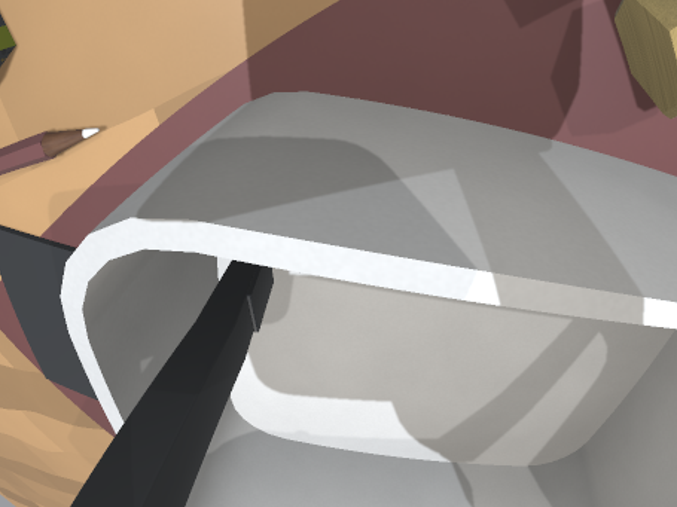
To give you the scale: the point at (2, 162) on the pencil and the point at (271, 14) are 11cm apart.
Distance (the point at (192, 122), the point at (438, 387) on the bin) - 12cm.
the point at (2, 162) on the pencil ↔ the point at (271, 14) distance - 11cm.
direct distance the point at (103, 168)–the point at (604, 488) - 23cm.
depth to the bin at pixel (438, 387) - 15cm.
